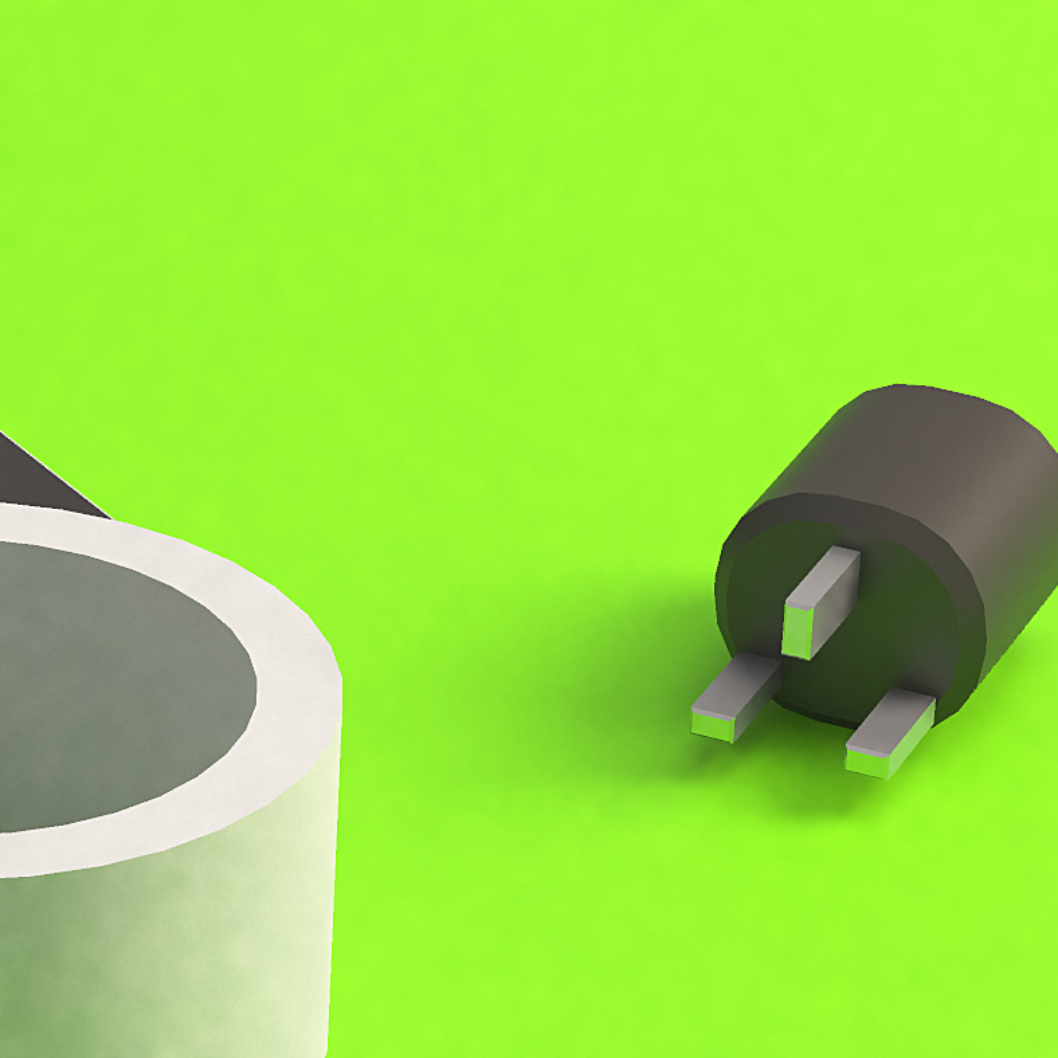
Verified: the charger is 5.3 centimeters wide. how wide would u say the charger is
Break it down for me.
True size = 5.3 cm (as stated)
There's nothing to calculate: the width is 5.3 cm.
